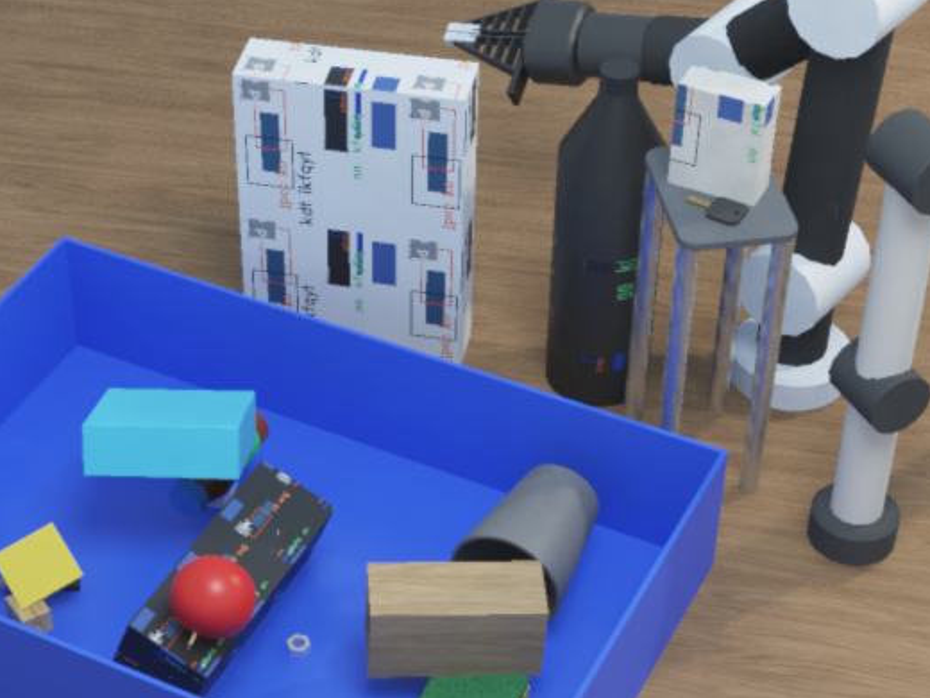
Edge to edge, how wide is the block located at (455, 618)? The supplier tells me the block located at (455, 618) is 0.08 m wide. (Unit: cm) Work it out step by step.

Actual span: about 8.0 cm, as given
So the width is 8.0 cm.
